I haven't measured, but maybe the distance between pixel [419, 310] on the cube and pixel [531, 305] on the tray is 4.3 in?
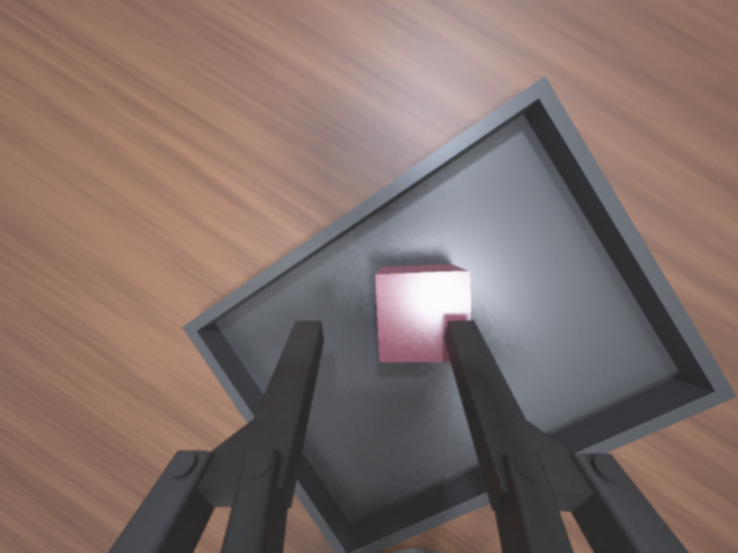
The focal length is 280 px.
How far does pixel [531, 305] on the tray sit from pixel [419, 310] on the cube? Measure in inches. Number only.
2.4
